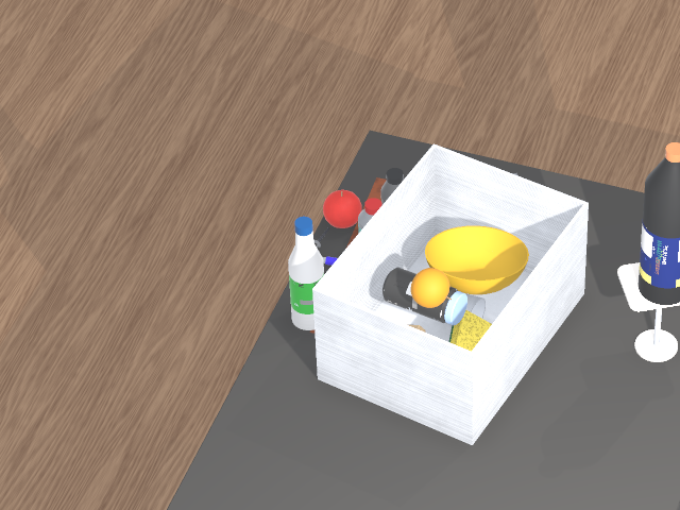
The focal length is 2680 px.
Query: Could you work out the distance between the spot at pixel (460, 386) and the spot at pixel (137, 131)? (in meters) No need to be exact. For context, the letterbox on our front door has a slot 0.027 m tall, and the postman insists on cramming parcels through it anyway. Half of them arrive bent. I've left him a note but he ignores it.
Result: About 2 m
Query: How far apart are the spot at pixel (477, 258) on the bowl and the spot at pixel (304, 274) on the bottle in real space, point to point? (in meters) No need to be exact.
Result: About 0.3 m
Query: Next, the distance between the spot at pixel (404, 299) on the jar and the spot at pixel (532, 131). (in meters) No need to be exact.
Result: About 1.7 m
